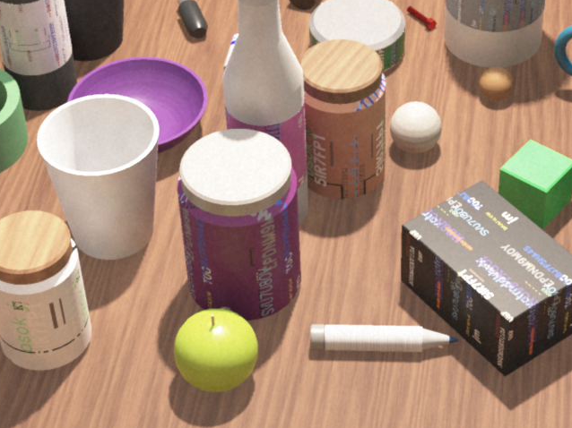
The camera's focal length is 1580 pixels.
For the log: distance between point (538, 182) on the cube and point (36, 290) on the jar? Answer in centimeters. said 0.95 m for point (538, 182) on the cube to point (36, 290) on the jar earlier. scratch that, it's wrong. 39.5
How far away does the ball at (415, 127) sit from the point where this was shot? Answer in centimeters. 127.8
